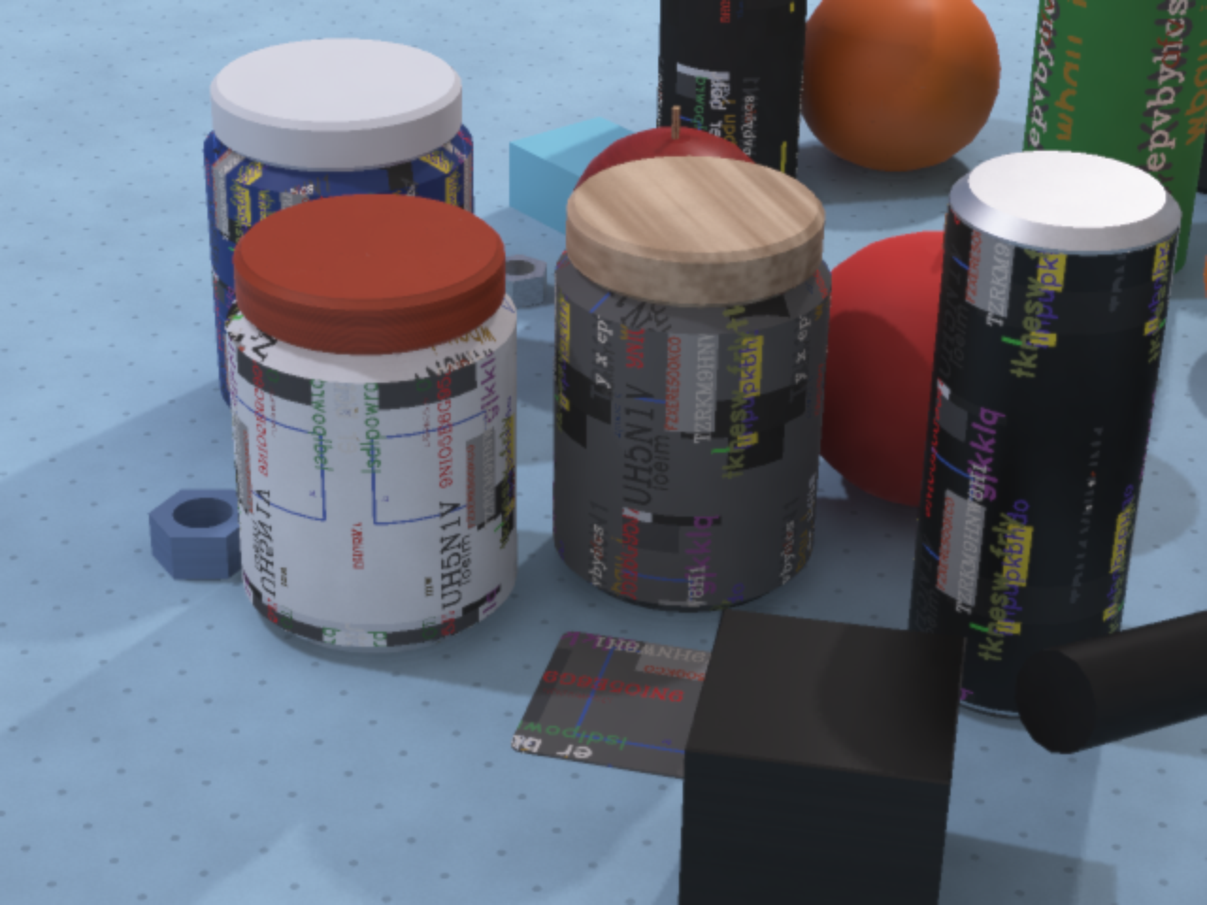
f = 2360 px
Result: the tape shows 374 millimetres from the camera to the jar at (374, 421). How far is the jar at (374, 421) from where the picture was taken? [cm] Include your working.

Depth ≈ 37.4 cm (given)
There's nothing to calculate: the depth is 37.4 cm.
